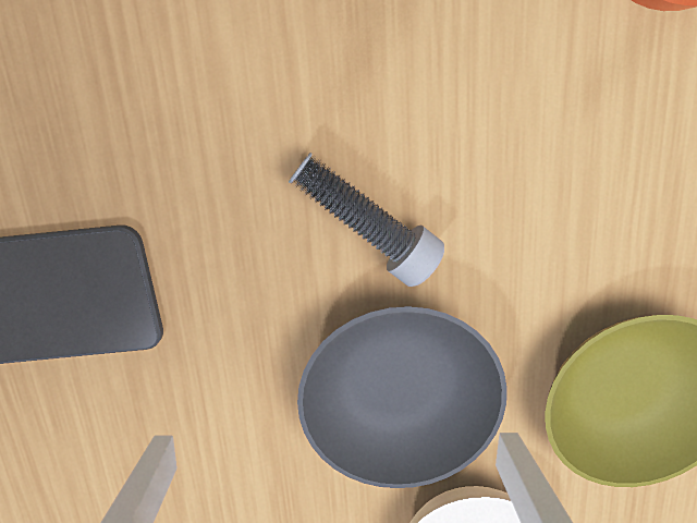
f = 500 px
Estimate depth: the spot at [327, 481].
13.4 inches
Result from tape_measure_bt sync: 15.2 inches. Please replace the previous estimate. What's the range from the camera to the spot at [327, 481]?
15.2 inches
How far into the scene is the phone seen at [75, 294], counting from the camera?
12.8 inches
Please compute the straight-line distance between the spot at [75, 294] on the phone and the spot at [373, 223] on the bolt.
7.8 inches
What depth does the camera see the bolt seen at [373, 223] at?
11.7 inches
